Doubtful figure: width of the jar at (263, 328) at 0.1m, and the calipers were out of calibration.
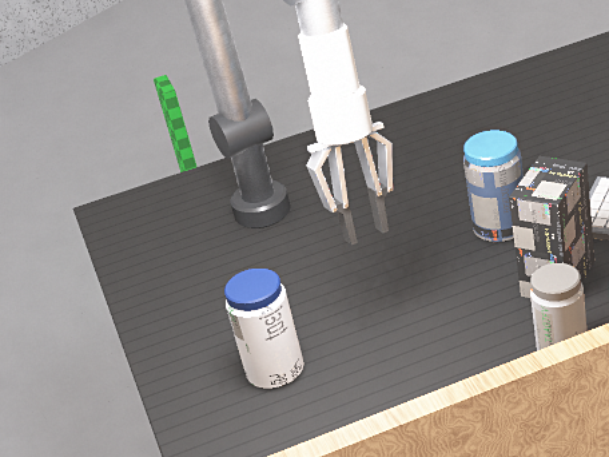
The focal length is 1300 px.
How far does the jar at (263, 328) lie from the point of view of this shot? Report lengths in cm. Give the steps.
Physical size ≈ 6.8 cm
Opposite edges: (236, 336), (291, 320)
Size in the image = √((291 − 236)² + (336 − 320)²) = 57 px
Depth = focal length × physical size ÷ size in the image = 1300 × 6.8 ÷ 57 = 155.1 cm
